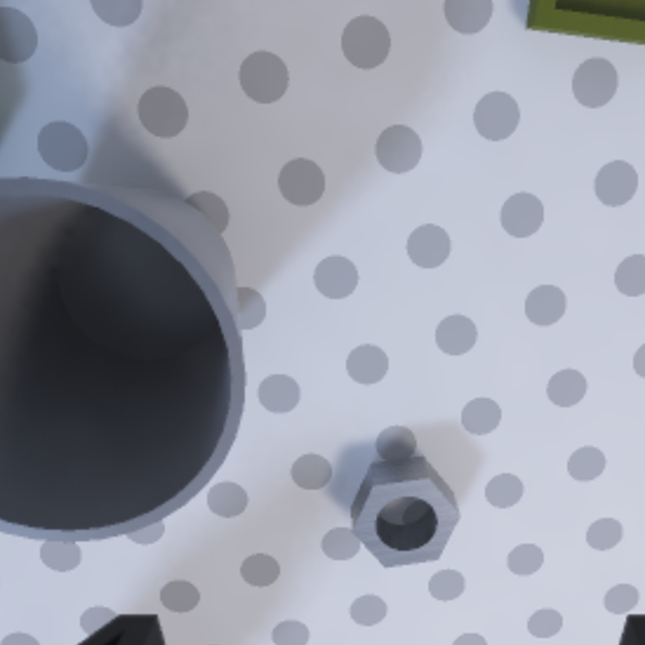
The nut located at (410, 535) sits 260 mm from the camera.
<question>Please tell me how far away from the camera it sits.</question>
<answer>260 mm</answer>
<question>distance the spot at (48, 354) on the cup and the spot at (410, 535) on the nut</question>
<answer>129 mm</answer>
